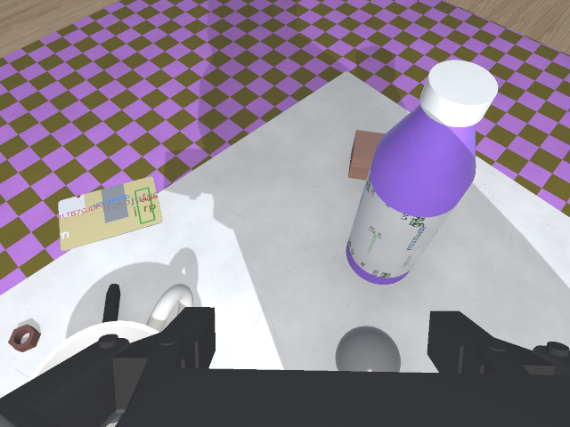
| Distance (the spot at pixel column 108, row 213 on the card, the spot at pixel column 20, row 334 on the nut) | 11.3 cm |
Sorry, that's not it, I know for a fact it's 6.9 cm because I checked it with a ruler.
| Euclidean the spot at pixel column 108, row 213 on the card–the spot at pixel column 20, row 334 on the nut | 6.9 cm |
